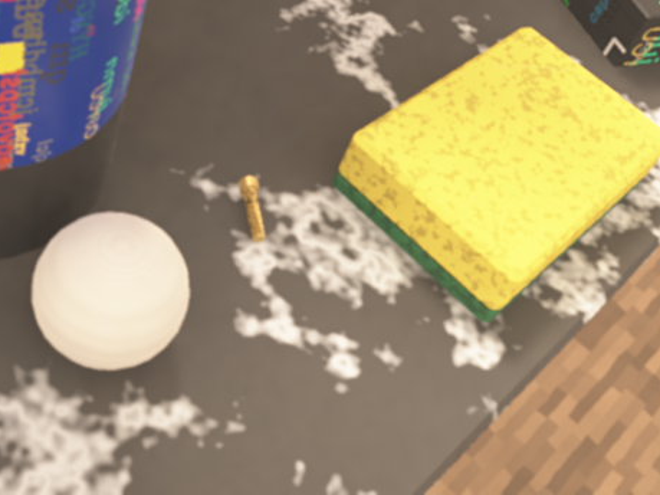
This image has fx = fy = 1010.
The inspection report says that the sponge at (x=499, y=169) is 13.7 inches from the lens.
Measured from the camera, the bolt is 13.4 inches away.
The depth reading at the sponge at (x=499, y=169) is 13.7 inches.
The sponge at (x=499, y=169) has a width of 3 inches.
